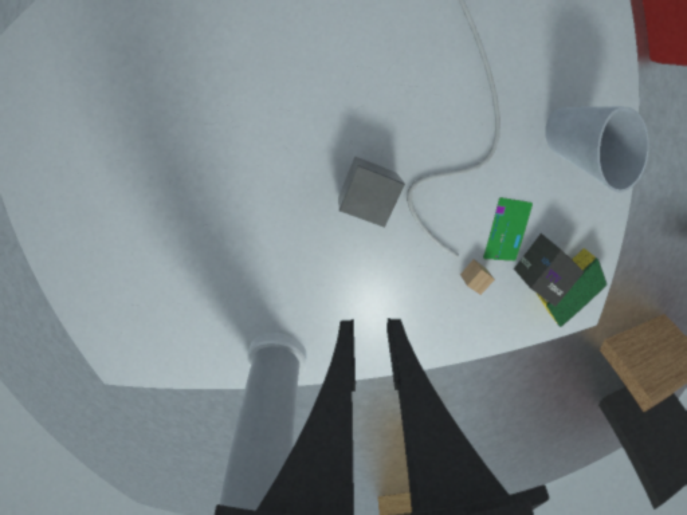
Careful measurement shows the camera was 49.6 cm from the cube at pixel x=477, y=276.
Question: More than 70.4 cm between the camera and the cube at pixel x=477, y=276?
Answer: nope

